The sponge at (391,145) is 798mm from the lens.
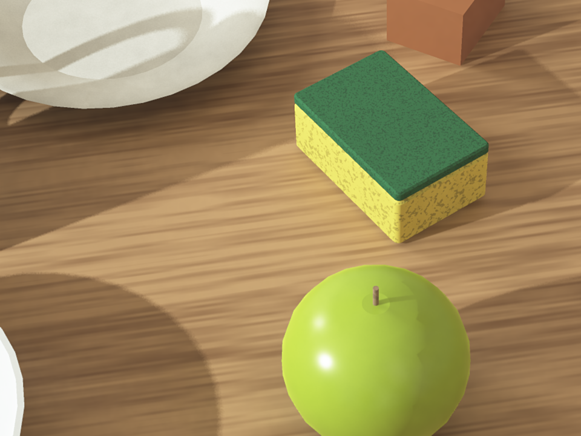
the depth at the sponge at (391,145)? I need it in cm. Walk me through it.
Distance from the camera ≈ 79.8 cm (given)
Answer: 79.8 cm
